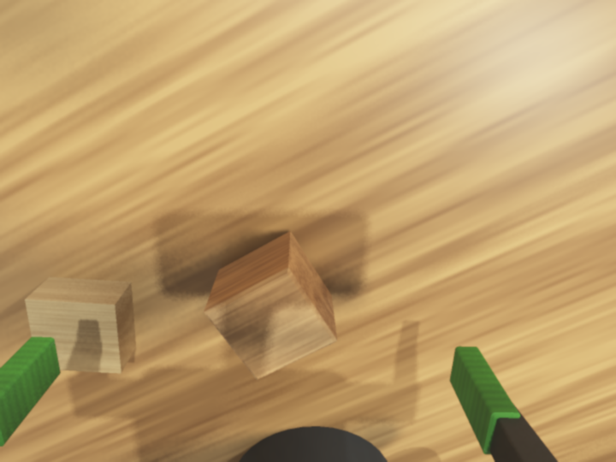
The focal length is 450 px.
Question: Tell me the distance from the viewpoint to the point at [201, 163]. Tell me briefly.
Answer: 0.151 metres, roughly.

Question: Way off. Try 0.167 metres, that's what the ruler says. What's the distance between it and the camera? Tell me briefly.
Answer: 0.167 metres.

